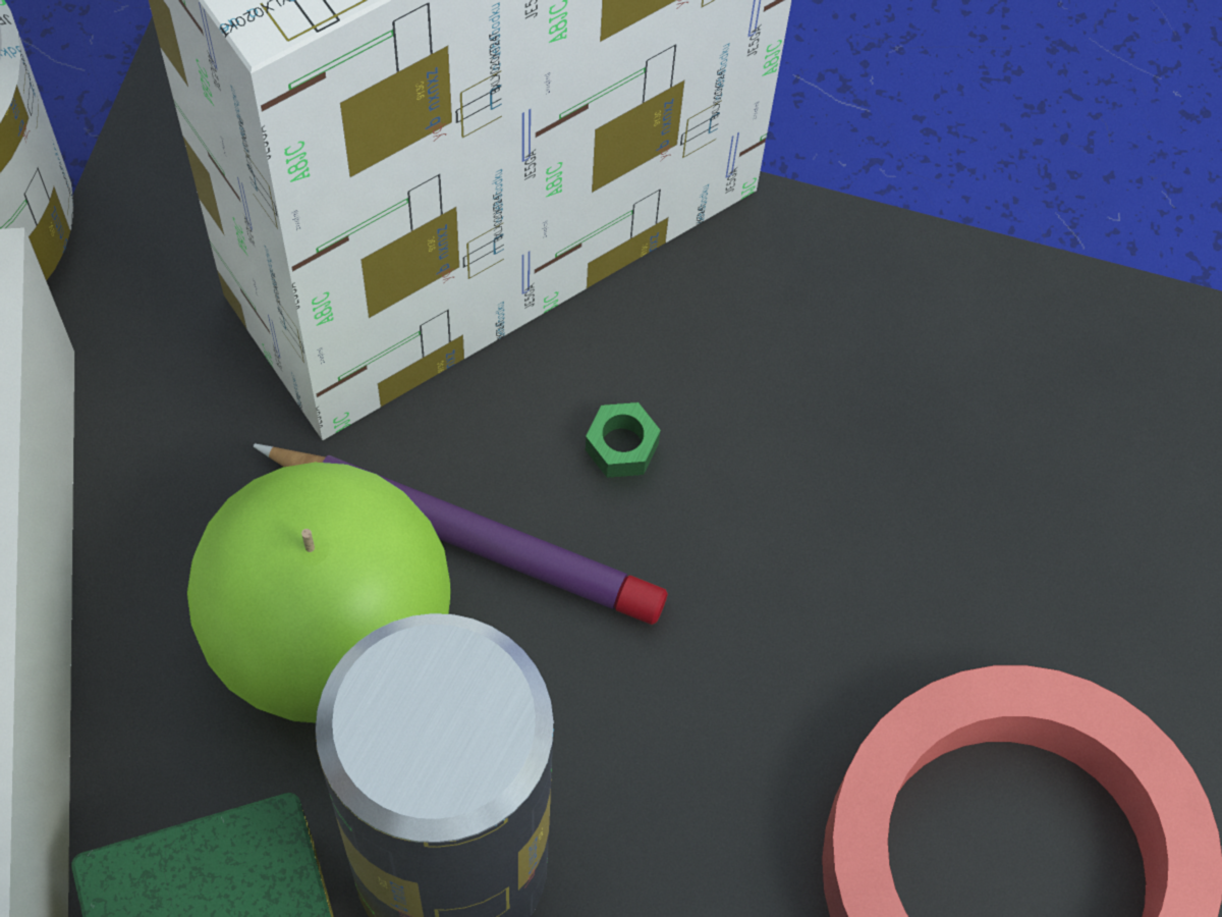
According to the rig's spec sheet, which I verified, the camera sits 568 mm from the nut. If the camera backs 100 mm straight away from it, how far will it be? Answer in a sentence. That comes to 668 mm.
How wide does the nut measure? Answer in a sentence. The width of the nut is 18 mm.
